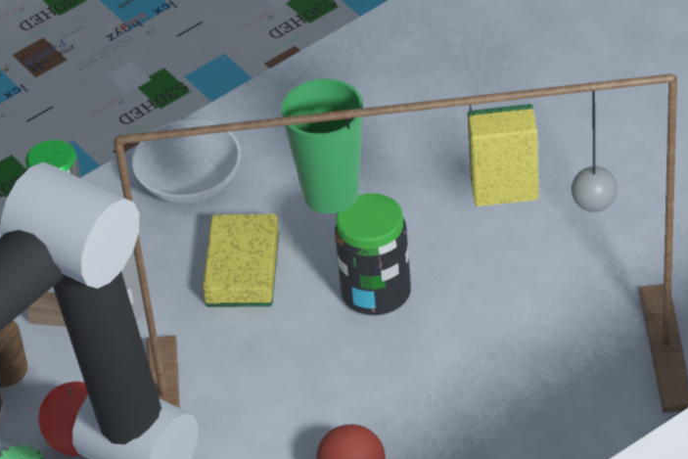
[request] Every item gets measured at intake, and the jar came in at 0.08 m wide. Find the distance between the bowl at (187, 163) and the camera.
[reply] 3.43 m
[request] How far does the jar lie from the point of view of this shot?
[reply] 3.15 m
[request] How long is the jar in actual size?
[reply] 0.14 m
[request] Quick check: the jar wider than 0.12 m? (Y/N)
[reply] N
